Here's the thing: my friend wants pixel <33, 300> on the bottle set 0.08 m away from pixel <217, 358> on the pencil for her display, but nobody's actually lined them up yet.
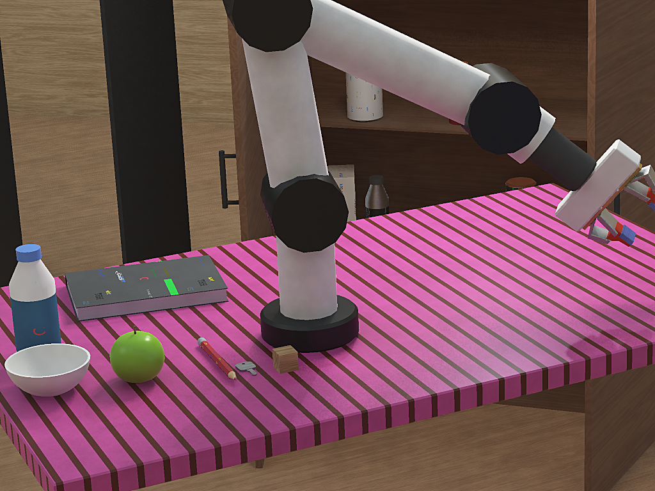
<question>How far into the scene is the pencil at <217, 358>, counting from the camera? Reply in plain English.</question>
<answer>The z-distance from the camera to the pencil at <217, 358> is 2.08 m.</answer>
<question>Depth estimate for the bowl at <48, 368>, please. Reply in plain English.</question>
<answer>The camera is separated from the bowl at <48, 368> by 2.07 m.</answer>
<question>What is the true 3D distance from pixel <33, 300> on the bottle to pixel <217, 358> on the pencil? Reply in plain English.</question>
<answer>The direct distance between pixel <33, 300> on the bottle and pixel <217, 358> on the pencil works out to 0.23 m.</answer>
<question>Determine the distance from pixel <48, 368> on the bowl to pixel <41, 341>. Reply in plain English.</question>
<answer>The direct distance between pixel <48, 368> on the bowl and pixel <41, 341> works out to 0.04 m.</answer>
